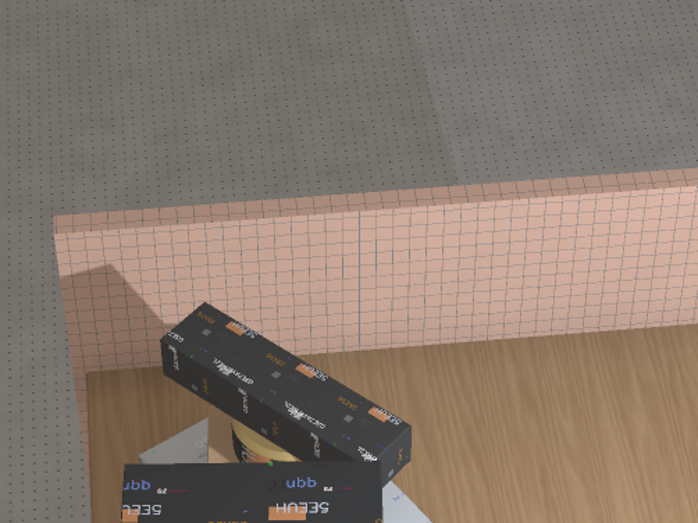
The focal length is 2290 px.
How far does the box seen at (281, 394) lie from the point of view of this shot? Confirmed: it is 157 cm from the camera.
157 cm.

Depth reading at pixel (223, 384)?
Around 159 cm.

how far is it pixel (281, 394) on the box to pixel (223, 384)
Around 4 cm.

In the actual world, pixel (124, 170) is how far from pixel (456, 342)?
Around 132 cm.

